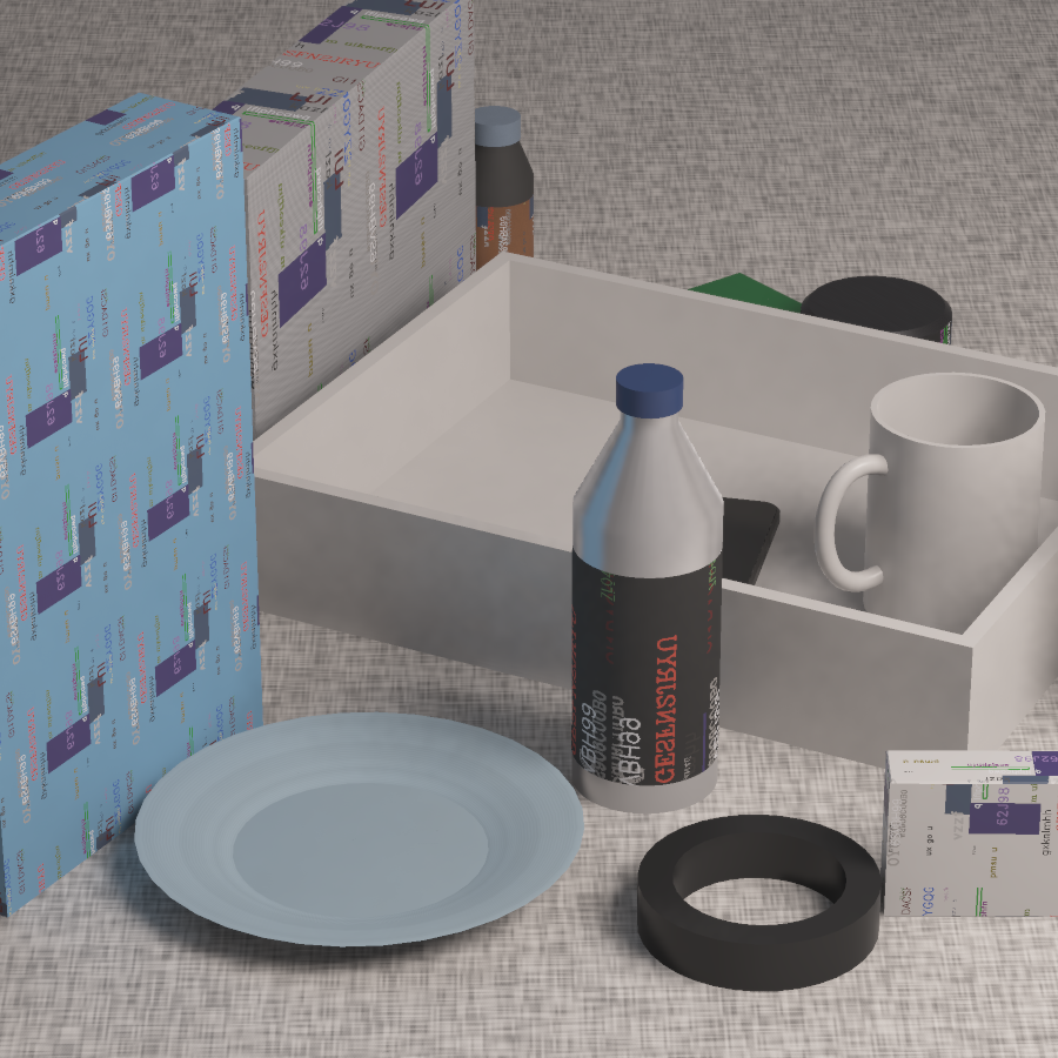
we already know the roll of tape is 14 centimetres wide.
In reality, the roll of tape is 14 centimetres wide.
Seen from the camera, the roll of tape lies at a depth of 238 centimetres.
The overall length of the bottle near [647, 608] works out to 28 centimetres.
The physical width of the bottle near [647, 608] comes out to 9 centimetres.
